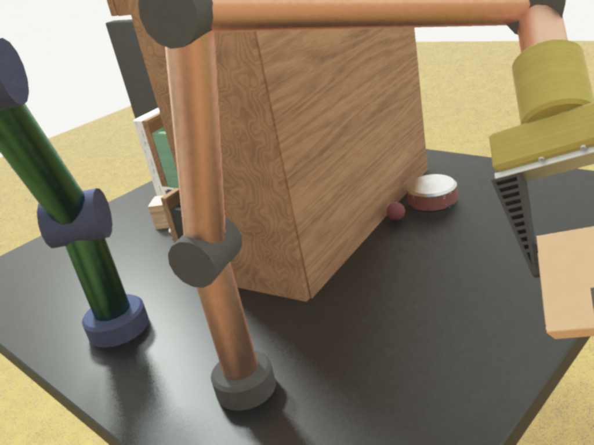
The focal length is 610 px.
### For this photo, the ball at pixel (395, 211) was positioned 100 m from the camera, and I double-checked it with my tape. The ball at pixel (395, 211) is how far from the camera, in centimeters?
That 100 m doesn't fit this picture. I'd estimate 101.6cm.

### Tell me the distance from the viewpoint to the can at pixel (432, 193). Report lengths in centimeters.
102.1cm.

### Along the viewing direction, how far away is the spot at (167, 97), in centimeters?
81.9cm.

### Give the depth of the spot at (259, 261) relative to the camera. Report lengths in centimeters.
88.1cm.

